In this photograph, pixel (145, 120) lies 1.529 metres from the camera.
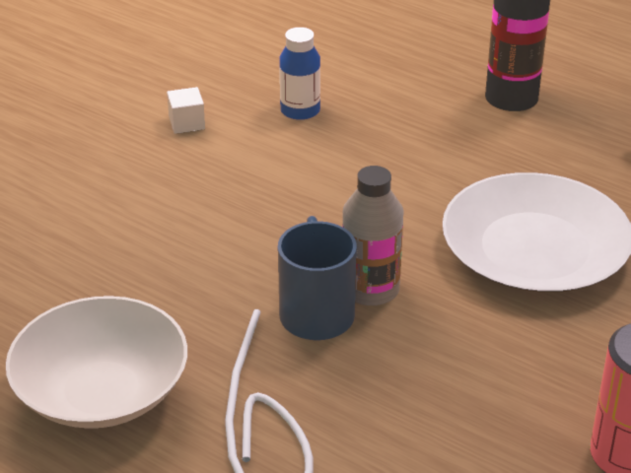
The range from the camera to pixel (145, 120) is 1.529 metres.
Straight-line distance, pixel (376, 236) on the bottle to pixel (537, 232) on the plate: 0.212 metres.
